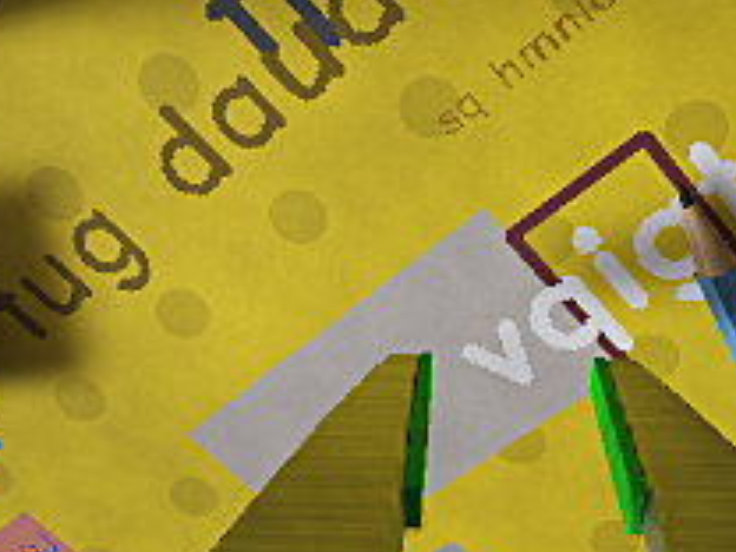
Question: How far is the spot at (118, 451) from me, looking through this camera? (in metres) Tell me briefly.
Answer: I'd say 0.199 m.

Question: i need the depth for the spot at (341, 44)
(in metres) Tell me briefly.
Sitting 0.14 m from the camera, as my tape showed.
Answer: You said it's 0.14 m.

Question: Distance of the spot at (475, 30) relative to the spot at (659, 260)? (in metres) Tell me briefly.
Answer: It comes to 0.064 m.

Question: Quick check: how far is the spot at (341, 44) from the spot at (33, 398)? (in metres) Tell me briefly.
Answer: It comes to 0.121 m.

